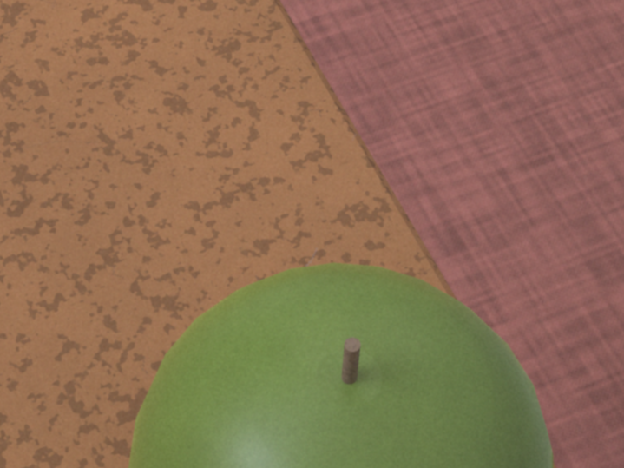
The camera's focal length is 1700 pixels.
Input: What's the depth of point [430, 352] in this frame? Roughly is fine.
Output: 11 inches
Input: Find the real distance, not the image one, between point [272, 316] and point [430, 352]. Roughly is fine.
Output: 1 inch
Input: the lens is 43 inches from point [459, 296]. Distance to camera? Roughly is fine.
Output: 43 inches
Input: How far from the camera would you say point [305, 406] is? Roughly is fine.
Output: 10 inches
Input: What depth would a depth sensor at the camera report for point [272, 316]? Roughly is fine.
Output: 11 inches
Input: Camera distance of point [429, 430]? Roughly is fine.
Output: 10 inches
